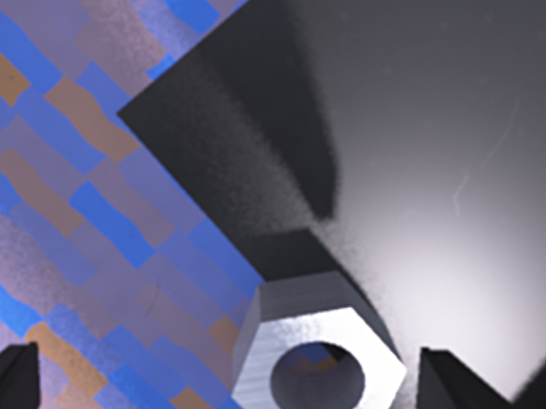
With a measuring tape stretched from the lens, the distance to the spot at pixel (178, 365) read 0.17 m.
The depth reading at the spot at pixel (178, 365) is 0.17 m.
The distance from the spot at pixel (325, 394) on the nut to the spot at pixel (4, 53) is 0.12 m.
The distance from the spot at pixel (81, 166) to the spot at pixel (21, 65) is 0.03 m.
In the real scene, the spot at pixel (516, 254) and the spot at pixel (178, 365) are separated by 0.1 m, point to point.
